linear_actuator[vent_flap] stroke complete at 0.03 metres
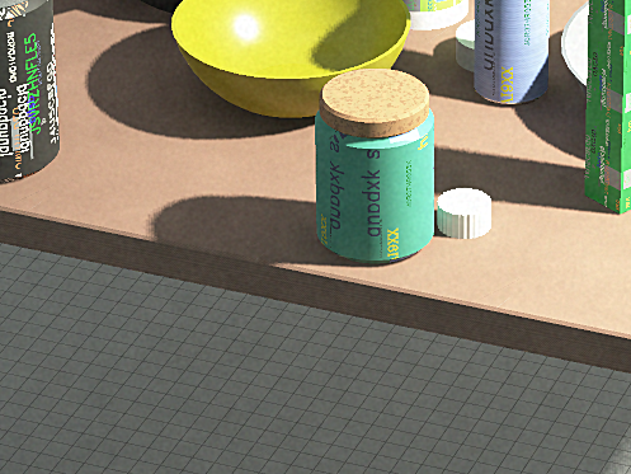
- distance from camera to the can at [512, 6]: 2.98 metres
